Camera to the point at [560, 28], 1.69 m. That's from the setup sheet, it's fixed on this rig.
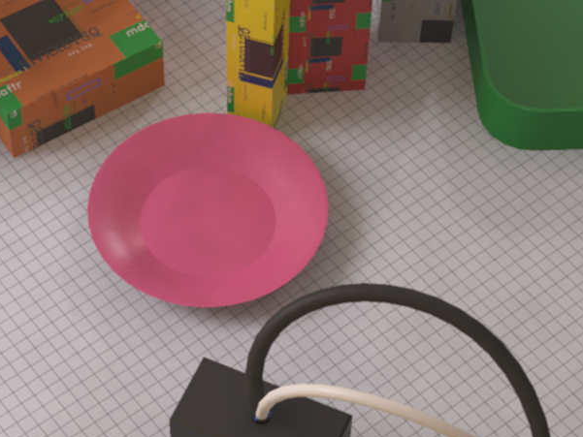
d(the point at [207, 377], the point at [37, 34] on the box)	0.4 m
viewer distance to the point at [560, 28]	1.69 m
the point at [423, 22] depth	1.66 m
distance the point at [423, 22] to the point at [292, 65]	0.14 m
